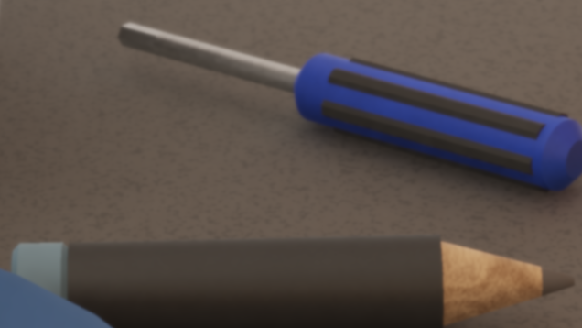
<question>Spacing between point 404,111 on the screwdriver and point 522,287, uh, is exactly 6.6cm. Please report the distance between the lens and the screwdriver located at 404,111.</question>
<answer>46.9cm.</answer>
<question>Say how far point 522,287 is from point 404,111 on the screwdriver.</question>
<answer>6.6cm.</answer>
